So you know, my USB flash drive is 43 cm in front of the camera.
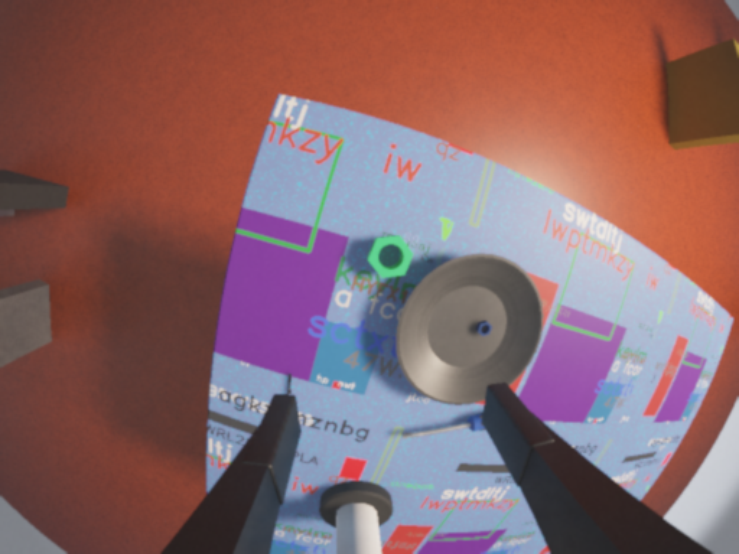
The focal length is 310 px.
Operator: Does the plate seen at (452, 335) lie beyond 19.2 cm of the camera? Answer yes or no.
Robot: Yes
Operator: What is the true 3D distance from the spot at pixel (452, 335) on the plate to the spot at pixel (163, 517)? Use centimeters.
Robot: 207.8
